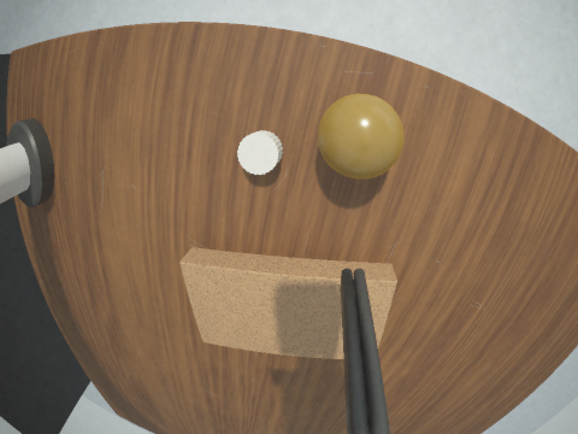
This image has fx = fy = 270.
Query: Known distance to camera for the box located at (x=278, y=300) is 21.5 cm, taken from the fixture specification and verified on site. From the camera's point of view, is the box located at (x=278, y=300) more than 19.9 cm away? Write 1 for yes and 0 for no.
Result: 1
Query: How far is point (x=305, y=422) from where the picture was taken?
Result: approx. 36.4 cm
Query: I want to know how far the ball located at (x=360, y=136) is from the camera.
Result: approx. 13 cm
